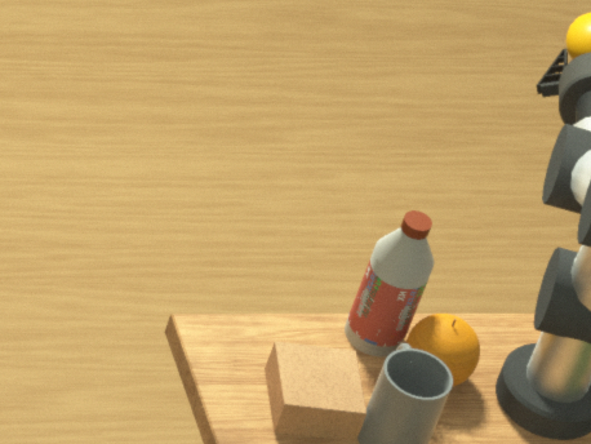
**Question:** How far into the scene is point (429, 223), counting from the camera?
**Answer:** 474 cm.

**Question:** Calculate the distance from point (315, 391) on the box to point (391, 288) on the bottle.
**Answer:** 15 cm.

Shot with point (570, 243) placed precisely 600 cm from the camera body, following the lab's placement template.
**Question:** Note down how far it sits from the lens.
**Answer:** 600 cm.

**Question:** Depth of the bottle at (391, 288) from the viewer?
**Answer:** 476 cm.

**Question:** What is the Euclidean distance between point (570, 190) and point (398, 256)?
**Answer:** 24 cm.

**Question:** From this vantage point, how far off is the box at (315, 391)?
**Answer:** 470 cm.

